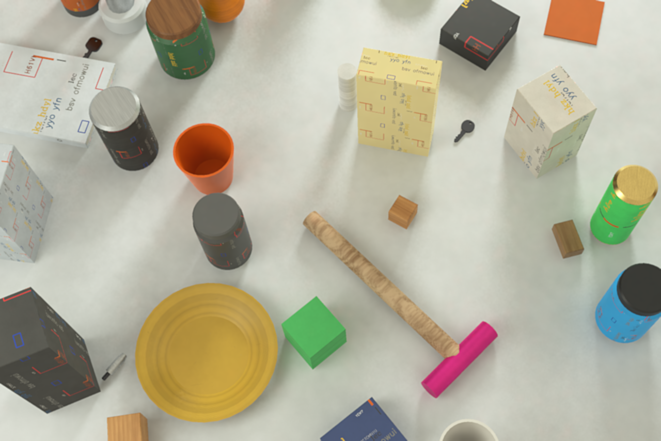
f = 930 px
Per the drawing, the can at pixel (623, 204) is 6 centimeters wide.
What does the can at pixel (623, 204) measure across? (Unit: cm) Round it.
I'll go with the given 6 centimeters.
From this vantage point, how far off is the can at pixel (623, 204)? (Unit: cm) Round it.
That's 126 centimeters.
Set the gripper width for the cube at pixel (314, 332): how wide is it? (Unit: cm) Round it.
7 centimeters wide.
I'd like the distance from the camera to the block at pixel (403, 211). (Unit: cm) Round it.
It's 138 centimeters away.
